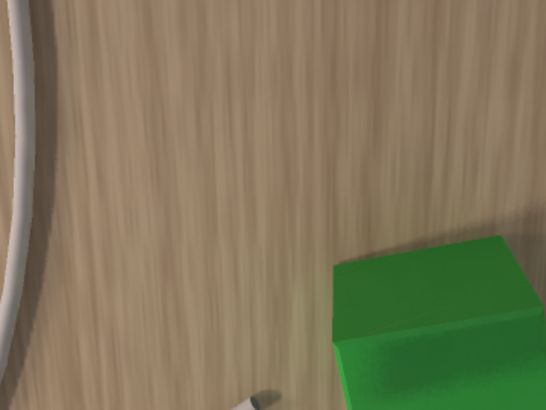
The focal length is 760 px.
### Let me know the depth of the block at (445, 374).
about 18.9 centimeters

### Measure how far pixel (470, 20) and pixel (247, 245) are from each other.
about 9.5 centimeters

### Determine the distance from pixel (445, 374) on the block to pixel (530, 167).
about 7.3 centimeters

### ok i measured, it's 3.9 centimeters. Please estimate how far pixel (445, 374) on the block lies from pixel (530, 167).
3.9 centimeters

